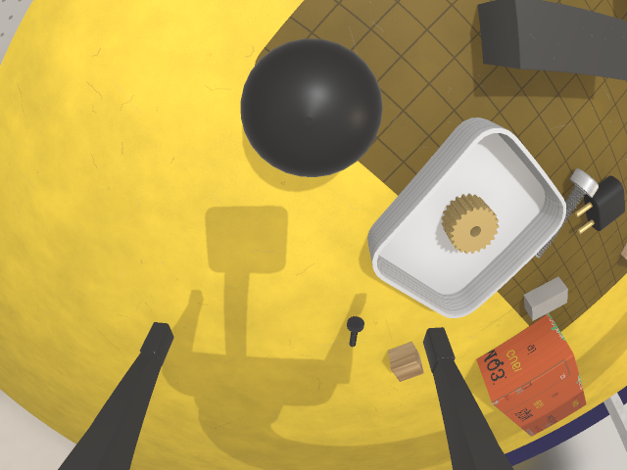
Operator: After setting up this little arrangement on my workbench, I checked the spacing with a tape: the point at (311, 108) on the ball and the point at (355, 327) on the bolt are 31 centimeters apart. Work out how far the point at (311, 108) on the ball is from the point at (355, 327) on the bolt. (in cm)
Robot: 31 centimeters
